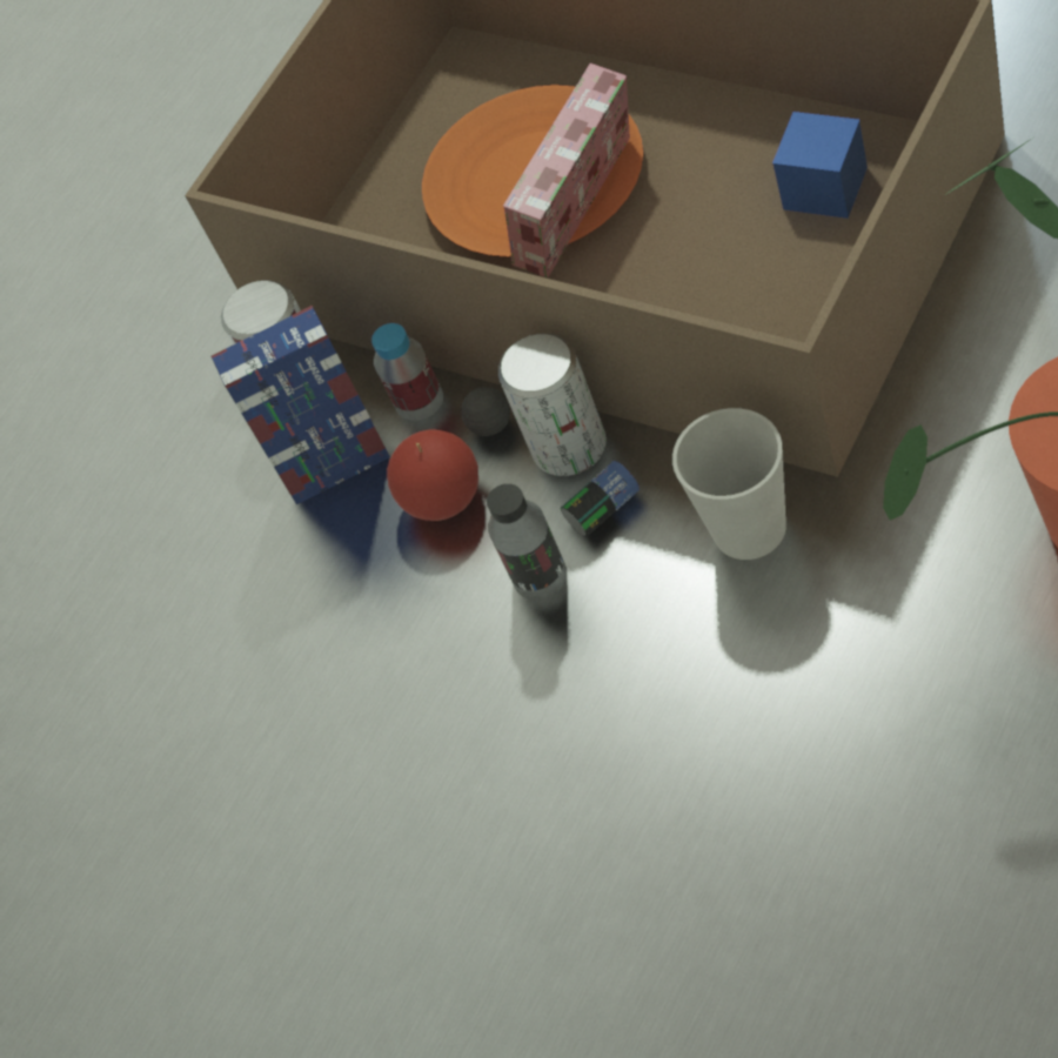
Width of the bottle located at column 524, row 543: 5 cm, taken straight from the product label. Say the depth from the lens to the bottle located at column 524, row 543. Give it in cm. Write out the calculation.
Physical size ≈ 5.0 cm (your figure)
Edges: (497, 553), (549, 529)
Apparent size = √((549 - 497)² + (553 - 529)²) = 57 px
Focal length ≈ 2160 px
Distance = focal length × physical size / apparent size = 2160 × 5.0 / 57 = 189.5 cm
